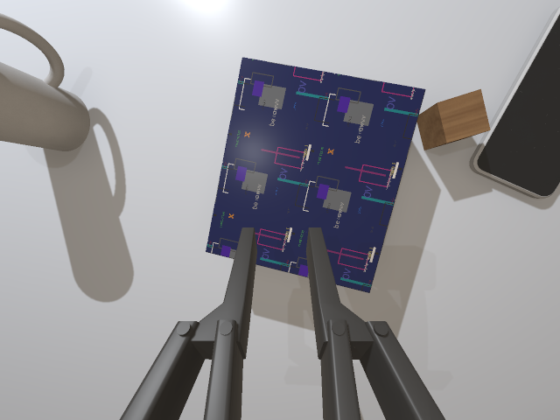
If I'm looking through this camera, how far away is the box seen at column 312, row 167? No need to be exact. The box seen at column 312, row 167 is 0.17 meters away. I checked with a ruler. 0.17 meters.
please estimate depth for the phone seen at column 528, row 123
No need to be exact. 0.19 meters.
